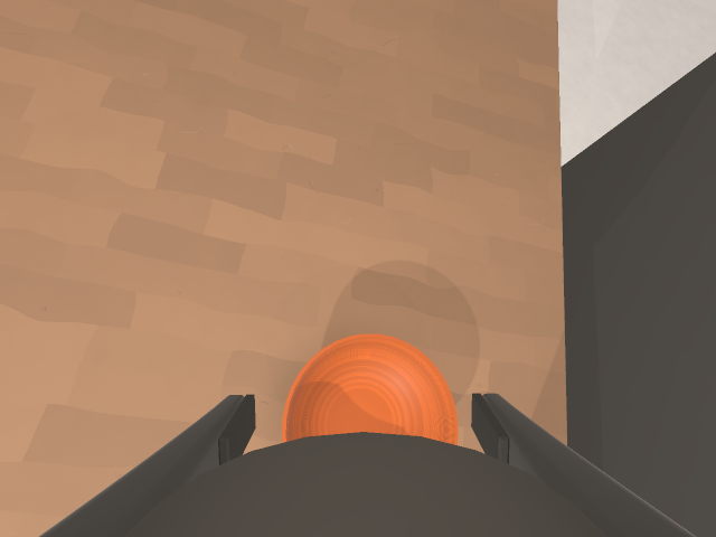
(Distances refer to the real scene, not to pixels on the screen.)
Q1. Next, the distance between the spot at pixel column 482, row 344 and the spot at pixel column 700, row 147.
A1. Approximately 558mm.

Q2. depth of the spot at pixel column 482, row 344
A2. Approximately 438mm.

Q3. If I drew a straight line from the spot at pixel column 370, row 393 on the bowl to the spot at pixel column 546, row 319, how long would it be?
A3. Approximately 210mm.

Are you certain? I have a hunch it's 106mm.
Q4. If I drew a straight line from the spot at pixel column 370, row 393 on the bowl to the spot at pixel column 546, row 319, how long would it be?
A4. Approximately 210mm.

